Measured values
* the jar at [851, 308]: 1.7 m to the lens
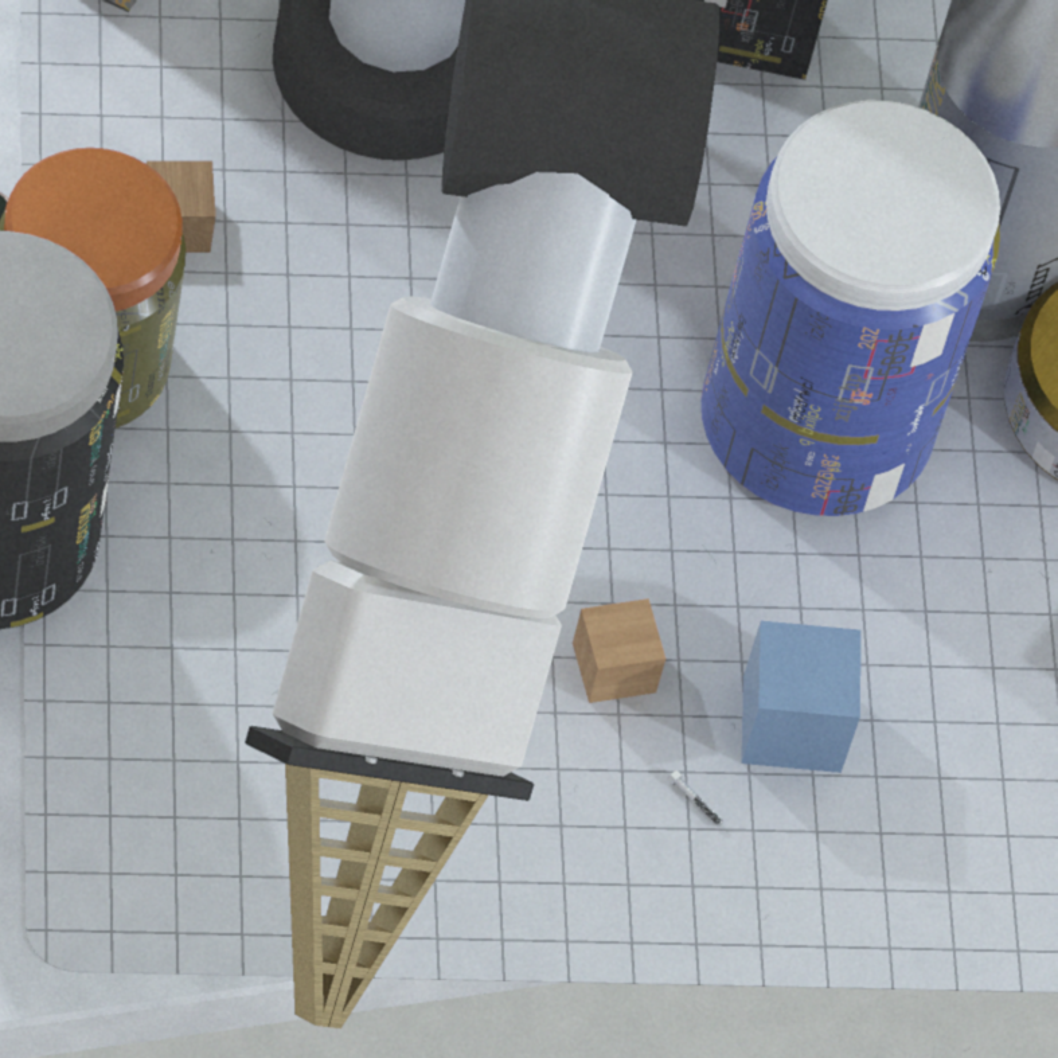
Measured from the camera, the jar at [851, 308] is 1.7 m away.
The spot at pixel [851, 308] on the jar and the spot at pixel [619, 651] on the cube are 0.1 m apart.
